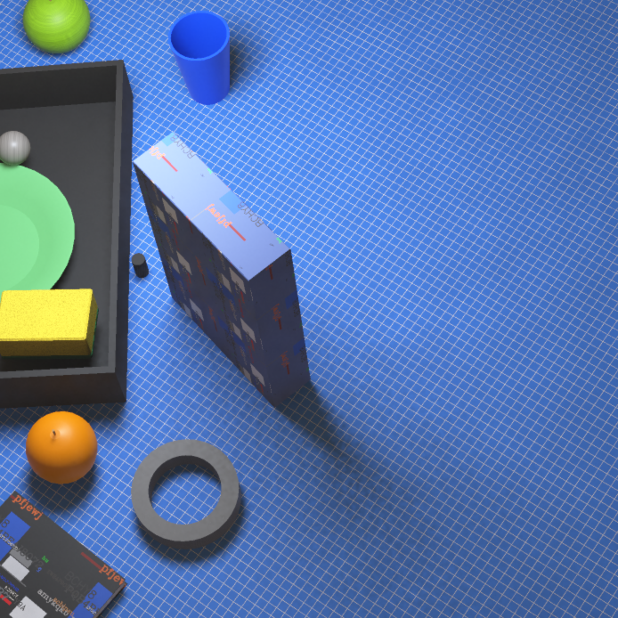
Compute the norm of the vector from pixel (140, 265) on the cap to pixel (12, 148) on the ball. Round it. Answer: Straight-line distance, pixel (140, 265) on the cap to pixel (12, 148) on the ball: 0.2 m.
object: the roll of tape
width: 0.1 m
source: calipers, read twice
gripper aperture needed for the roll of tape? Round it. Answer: For the roll of tape, the width is 0.1 m.
